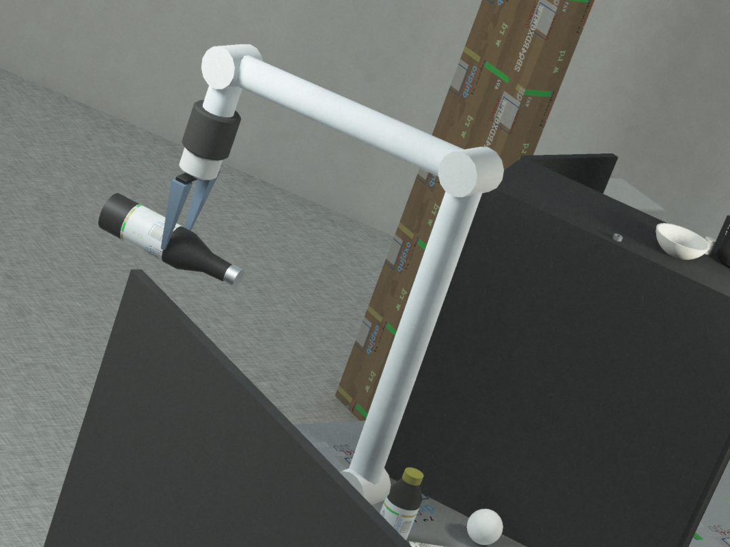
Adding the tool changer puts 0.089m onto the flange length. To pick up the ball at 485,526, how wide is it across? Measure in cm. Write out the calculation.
Depth: about 321.8 cm
Endpoints: (467, 526), (502, 526)
Size in the image = 502 - 467 = 35 px
Focal length: about 2050 px
Actual size = depth * size in the image / focal length = 321.8 * 35 / 2050 = 5.5 cm
